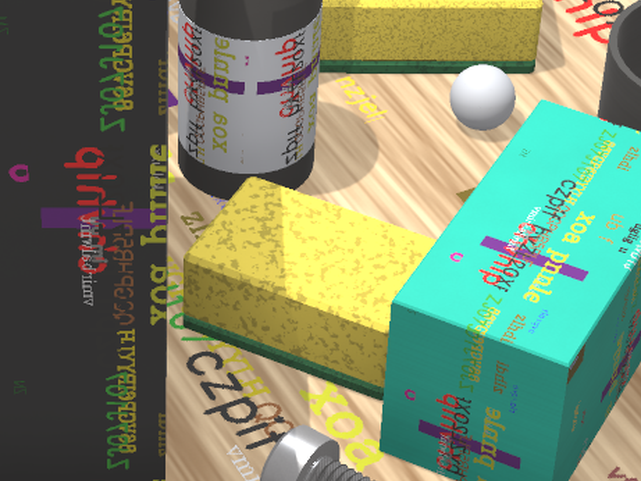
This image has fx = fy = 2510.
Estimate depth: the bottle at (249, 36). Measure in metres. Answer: 0.961 m.
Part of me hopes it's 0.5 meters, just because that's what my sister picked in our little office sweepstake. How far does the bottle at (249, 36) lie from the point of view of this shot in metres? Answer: 0.961 m.
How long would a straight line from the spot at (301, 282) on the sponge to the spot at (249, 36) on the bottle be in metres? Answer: 0.103 m.
